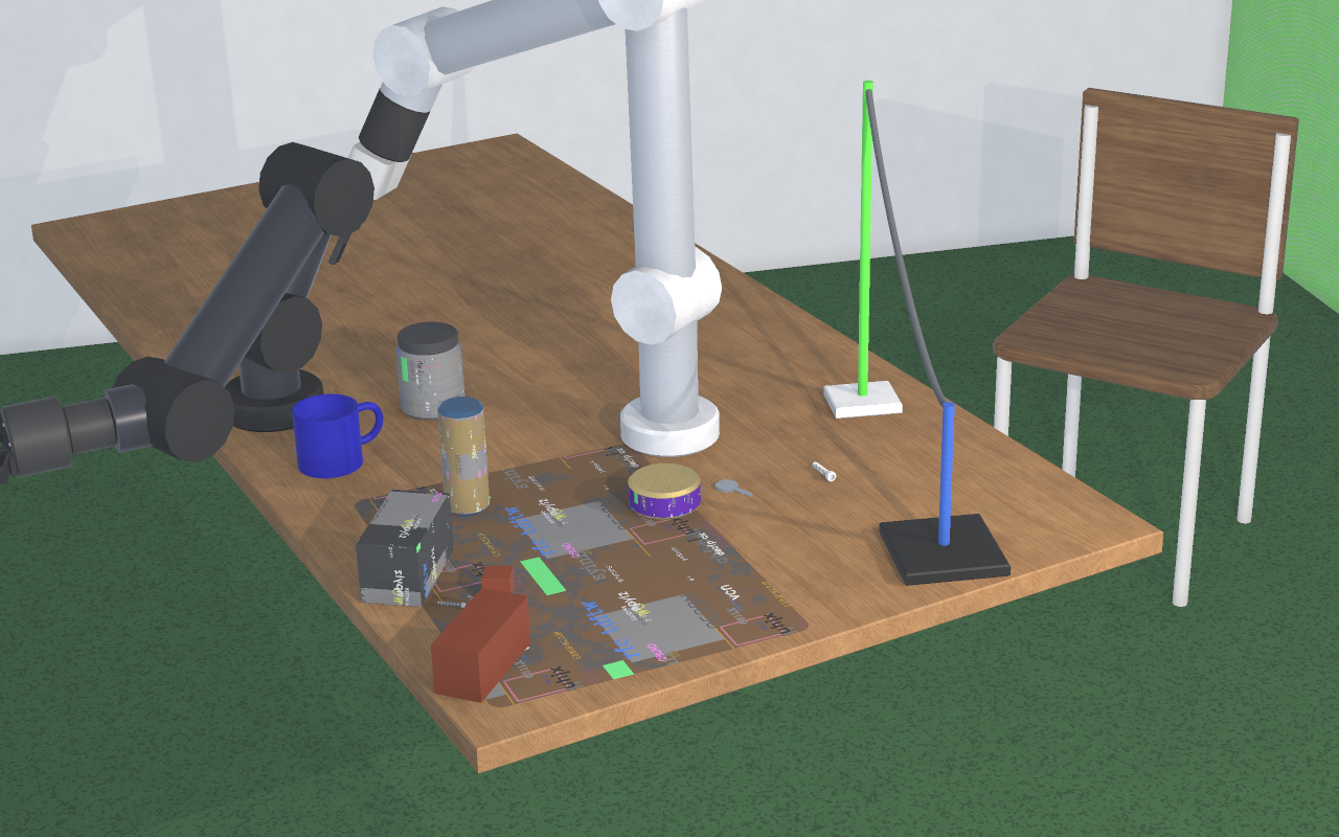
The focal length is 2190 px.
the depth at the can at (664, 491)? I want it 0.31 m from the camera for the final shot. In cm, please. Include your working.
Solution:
True size ≈ 8.3 cm
Edges: (629, 491), (700, 491)
Size in the image = 700 - 629 = 71 px
Distance from the camera = focal length * true size / size in the image = 2190 * 8.3 / 71 = 256.0 cm
